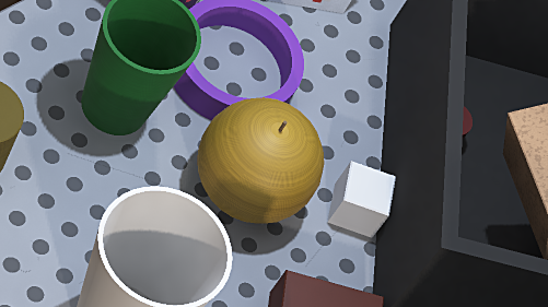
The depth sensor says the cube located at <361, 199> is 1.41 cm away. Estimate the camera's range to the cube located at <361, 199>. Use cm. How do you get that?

1.41 cm can't be right, so I'll go by the picture.
Actual size ~ 4.3 cm
Edges: (334, 189), (390, 209)
Apparent size = sqrt((390 - 334)**2 + (209 - 189)**2) = 59 px
Focal length ~ 2070 px
Depth = focal length * actual size / apparent size = 2070 * 4.3 / 59 = 150.9 cm
